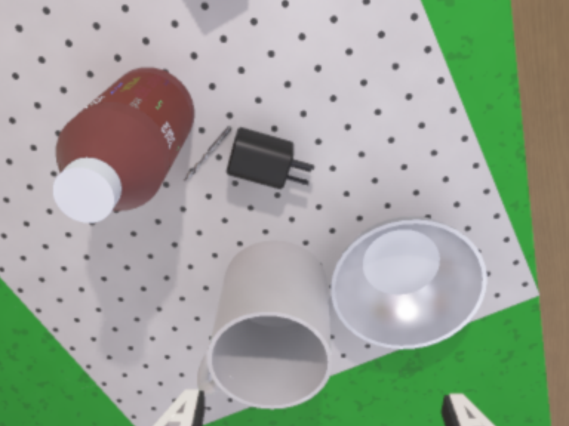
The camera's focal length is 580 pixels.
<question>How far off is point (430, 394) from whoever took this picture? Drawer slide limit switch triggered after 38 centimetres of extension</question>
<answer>That's 53.2 centimetres.</answer>
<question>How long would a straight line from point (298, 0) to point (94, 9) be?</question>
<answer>My estimate is 13.6 centimetres.</answer>
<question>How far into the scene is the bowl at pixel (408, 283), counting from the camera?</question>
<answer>I'd say 47.3 centimetres.</answer>
